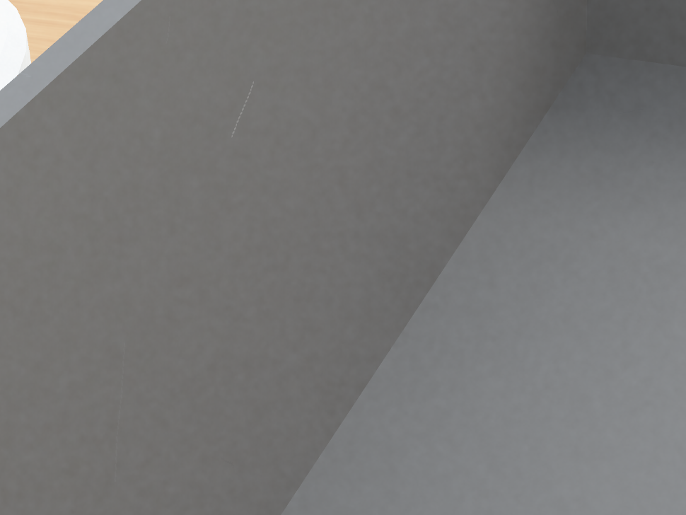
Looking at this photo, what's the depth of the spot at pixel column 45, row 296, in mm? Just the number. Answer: 261
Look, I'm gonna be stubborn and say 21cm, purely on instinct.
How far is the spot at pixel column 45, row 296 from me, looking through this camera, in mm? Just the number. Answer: 261
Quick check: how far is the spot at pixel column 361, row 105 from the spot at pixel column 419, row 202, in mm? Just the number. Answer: 45
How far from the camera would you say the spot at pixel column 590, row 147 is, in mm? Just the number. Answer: 462
